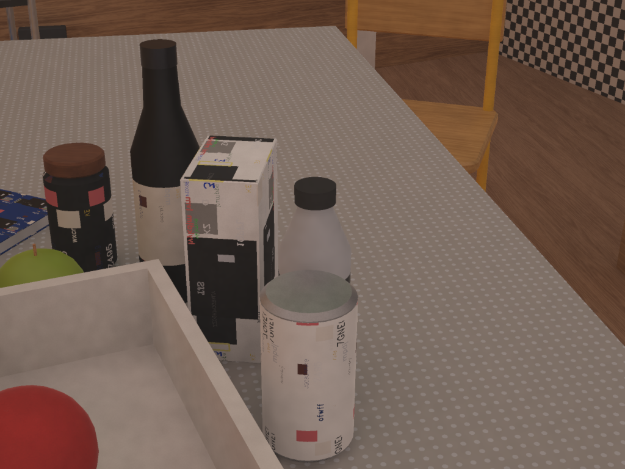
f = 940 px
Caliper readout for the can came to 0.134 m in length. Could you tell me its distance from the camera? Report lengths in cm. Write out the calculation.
True span ≈ 13.4 cm (given)
Edge pixels: (308, 270), (308, 461)
Span in pixels = 461 - 270 = 191 px
Depth = focal length × true span / span in pixels = 940 × 13.4 / 191 = 65.9 cm
